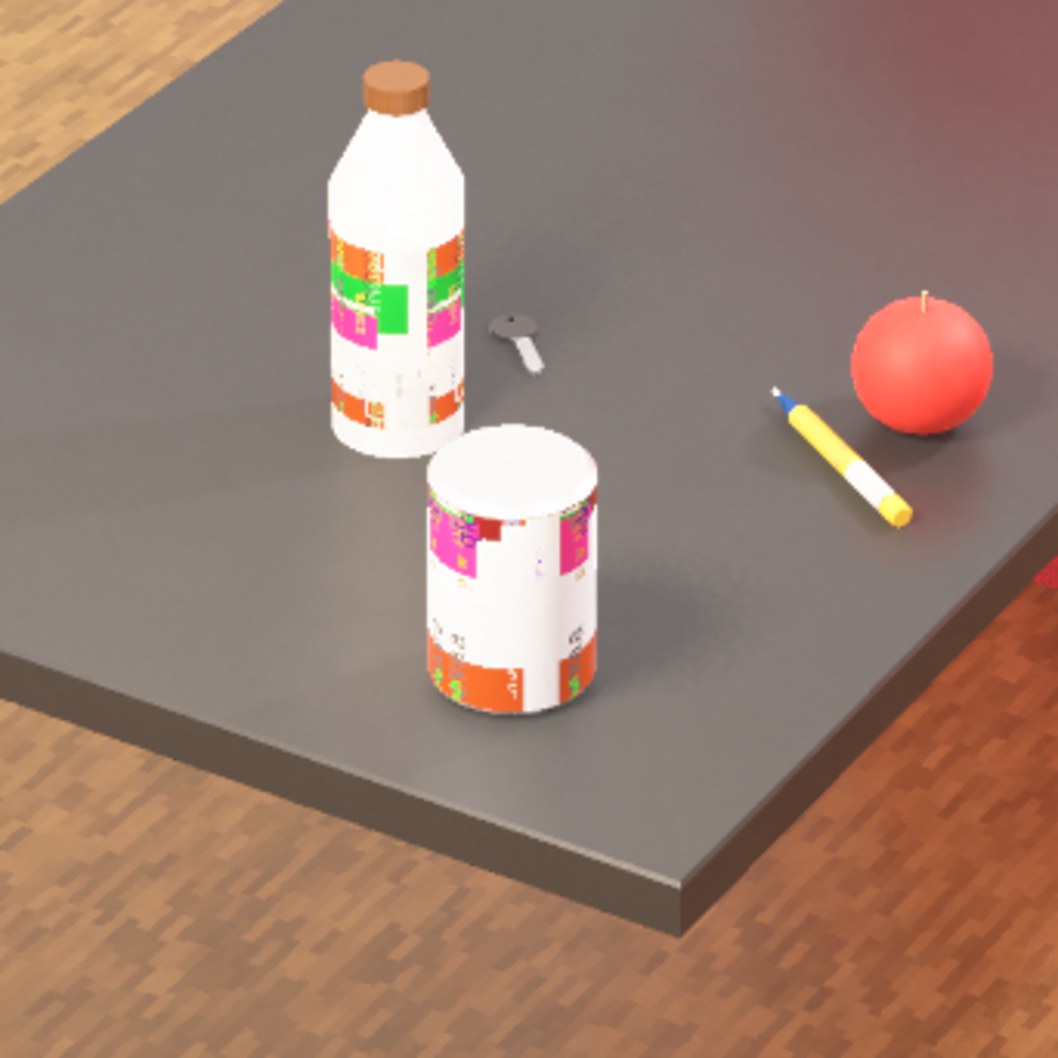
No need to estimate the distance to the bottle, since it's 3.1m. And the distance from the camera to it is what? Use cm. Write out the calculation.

Distance ≈ 310.0 cm (given)
Answer: 310.0 cm
